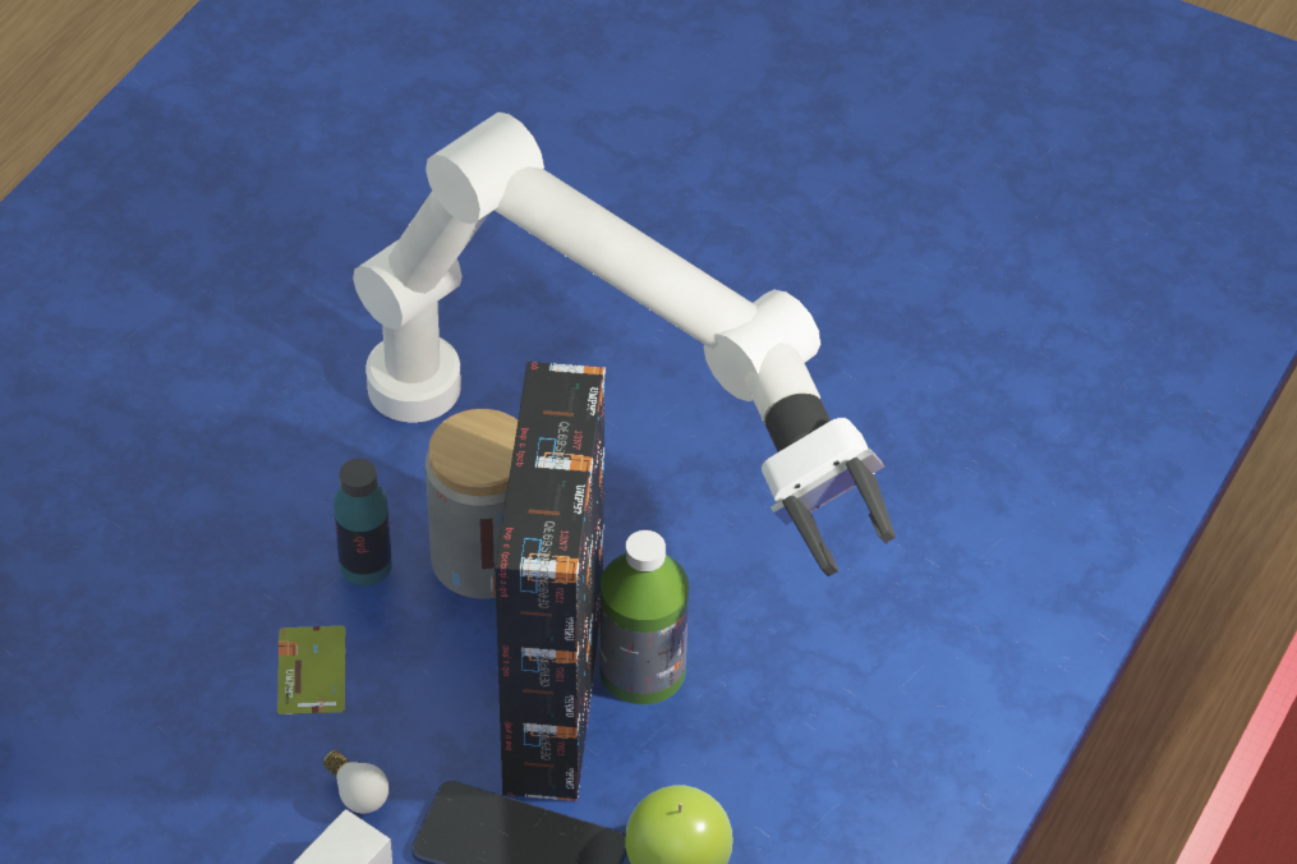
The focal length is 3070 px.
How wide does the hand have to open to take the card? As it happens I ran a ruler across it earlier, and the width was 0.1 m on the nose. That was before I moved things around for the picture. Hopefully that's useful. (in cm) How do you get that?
Actual span = 10.0 cm (from the question)
No estimate is needed, so the answer is 10.0 cm.
